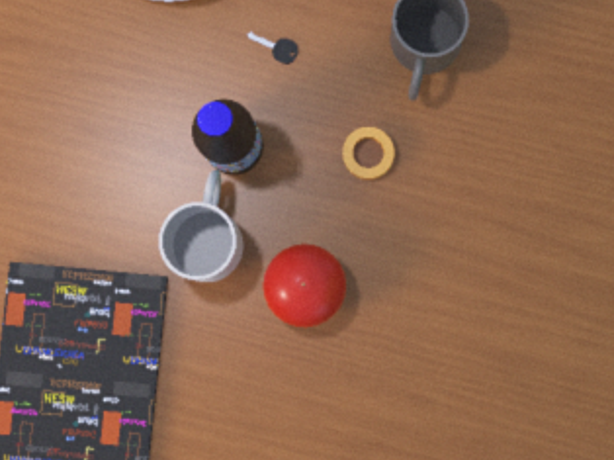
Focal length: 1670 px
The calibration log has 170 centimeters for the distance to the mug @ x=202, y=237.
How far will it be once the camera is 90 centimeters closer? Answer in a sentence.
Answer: That comes to 80 centimeters.
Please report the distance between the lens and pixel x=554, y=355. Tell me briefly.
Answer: 169 centimeters from the camera.
